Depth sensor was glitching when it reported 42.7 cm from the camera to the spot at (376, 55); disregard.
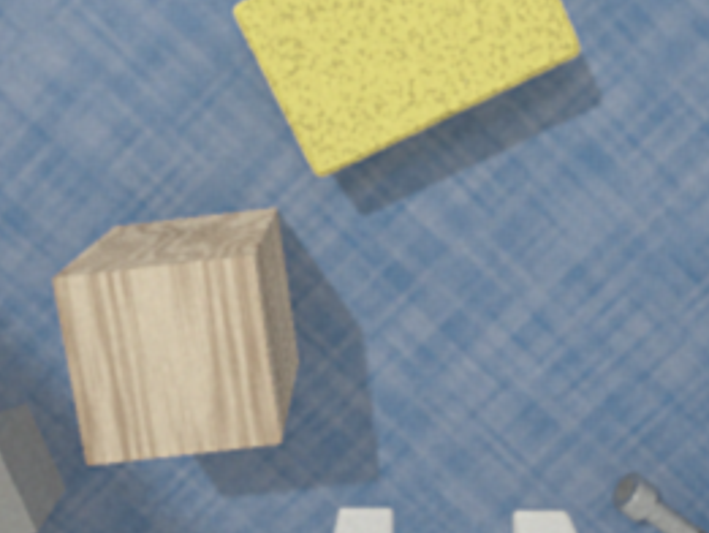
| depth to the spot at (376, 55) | 25.3 cm. |
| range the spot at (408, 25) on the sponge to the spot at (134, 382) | 13.5 cm. |
